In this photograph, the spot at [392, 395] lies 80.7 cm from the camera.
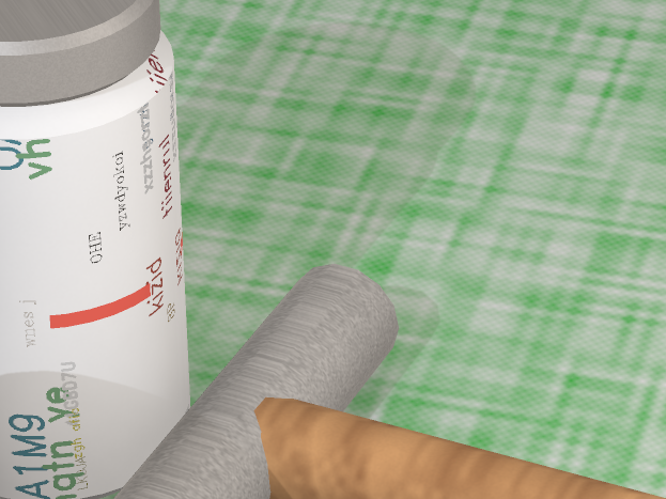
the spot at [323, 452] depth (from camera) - 74.3 cm
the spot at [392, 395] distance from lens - 80.7 cm
